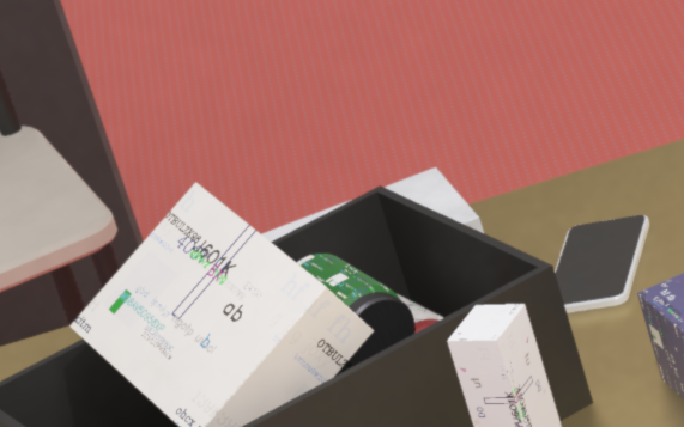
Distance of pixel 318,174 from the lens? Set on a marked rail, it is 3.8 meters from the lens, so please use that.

3.8 meters

